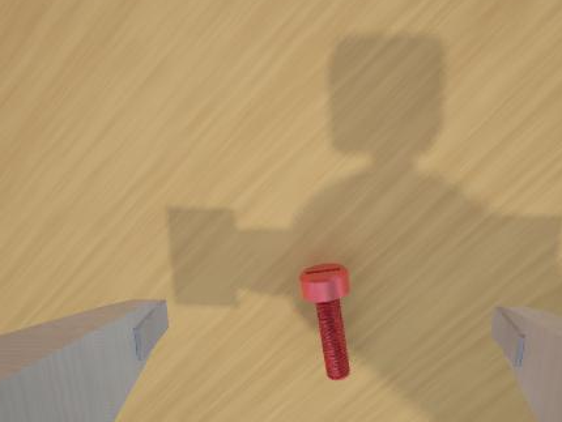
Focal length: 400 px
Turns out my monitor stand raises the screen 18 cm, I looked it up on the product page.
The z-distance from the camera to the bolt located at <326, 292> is 14 cm.
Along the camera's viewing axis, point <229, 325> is 17 cm out.
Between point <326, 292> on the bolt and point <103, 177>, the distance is 10 cm.
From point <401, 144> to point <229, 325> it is 10 cm.
